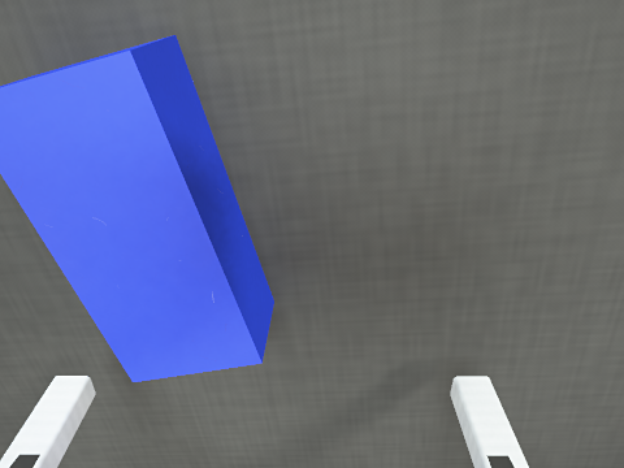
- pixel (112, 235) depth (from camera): 8.4 cm.
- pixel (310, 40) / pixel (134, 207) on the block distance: 4.5 cm.
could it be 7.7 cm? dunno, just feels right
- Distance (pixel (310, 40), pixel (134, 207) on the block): 4.5 cm.
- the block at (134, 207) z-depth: 8.1 cm.
